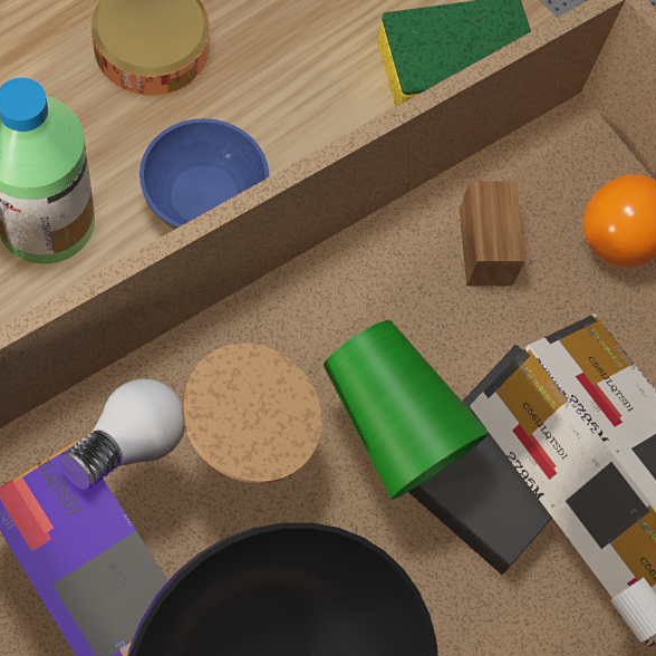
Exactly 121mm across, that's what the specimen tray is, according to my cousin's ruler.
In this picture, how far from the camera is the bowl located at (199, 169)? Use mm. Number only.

996

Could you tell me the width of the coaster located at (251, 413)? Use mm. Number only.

87

